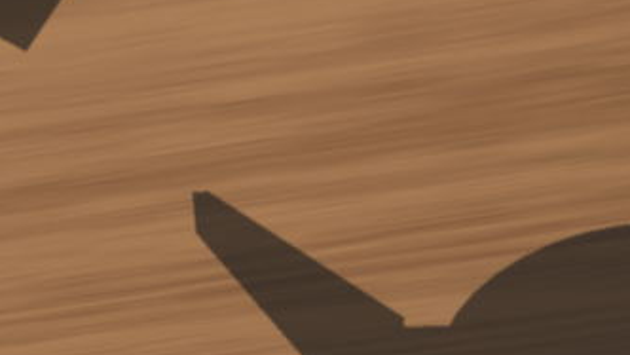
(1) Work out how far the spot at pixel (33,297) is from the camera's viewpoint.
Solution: 24.1 cm
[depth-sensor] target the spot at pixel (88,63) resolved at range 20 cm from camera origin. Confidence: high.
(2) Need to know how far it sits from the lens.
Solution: 20 cm
